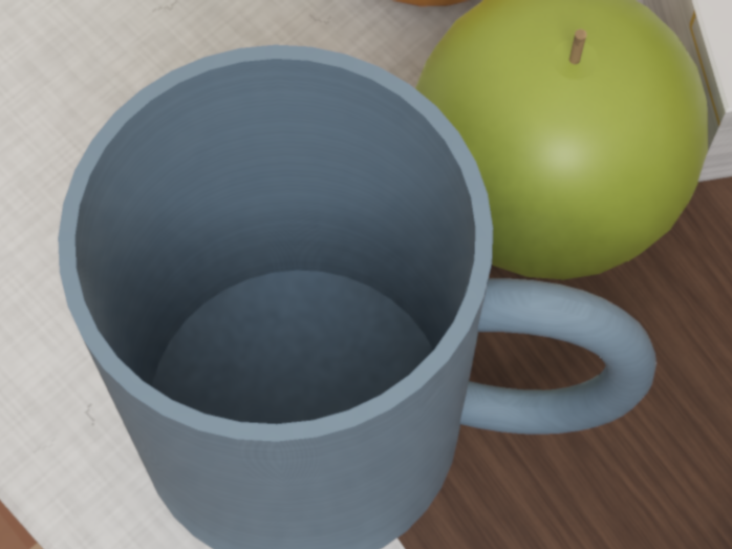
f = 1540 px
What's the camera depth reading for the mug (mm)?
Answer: 375 millimetres
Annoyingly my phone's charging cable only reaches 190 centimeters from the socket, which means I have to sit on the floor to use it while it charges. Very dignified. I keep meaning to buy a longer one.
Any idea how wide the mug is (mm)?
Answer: 77 millimetres
